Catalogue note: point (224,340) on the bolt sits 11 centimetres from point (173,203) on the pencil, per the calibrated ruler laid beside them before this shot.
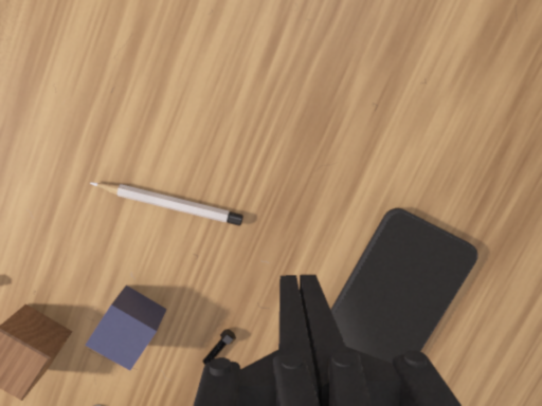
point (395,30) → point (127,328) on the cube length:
27 centimetres
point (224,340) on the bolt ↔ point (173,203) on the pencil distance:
11 centimetres
